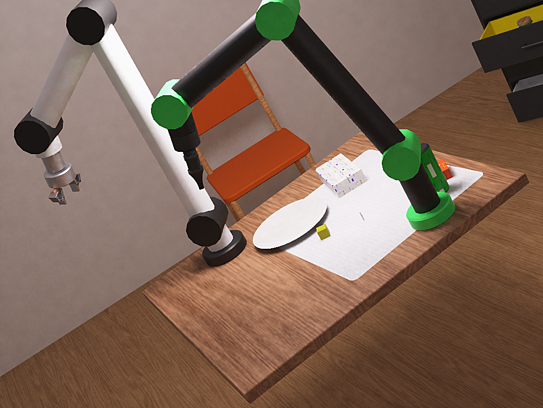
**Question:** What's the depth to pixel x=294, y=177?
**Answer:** Roughly 4.87 meters.

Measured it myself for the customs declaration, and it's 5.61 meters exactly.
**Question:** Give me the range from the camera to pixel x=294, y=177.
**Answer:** That's given as 5.61 meters.

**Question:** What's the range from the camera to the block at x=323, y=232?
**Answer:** That's 2.79 meters.

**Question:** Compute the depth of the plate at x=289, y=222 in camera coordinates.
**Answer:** The camera is 3.01 meters from the plate at x=289, y=222.

